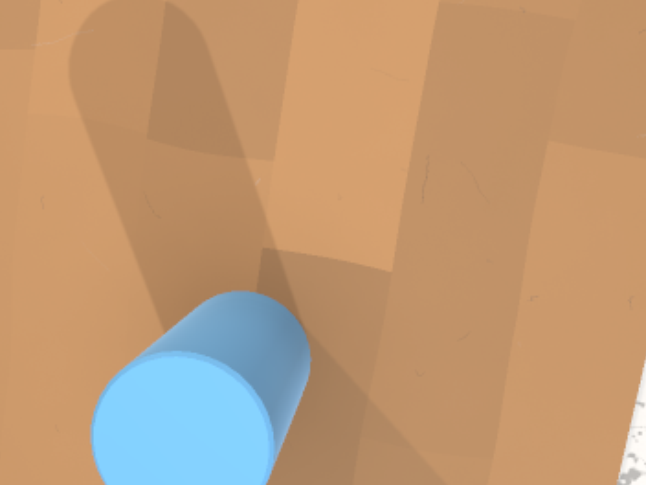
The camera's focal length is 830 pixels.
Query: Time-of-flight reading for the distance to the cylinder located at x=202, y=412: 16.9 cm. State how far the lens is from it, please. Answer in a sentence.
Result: The answer is 16.9 cm.
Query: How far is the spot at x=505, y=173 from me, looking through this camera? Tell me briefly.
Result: Depth: 22.4 cm.
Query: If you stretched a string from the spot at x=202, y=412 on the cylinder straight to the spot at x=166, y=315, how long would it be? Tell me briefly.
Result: 7.4 cm
